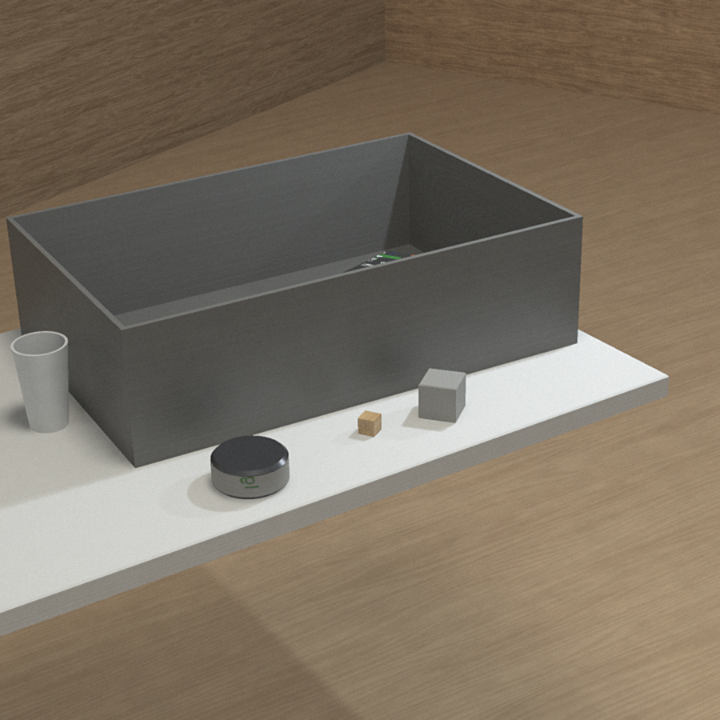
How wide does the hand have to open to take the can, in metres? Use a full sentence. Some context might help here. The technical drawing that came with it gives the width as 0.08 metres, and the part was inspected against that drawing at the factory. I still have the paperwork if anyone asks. Measured across, the can comes to 0.08 metres.
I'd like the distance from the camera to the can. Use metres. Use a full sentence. Seen from the camera, the can lies at a depth of 1.56 metres.
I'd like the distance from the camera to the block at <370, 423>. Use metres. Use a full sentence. The distance between the lens and the block at <370, 423> is 1.67 metres.
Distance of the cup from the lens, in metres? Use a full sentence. Relative to the camera, the cup sits at a depth of 1.69 metres.
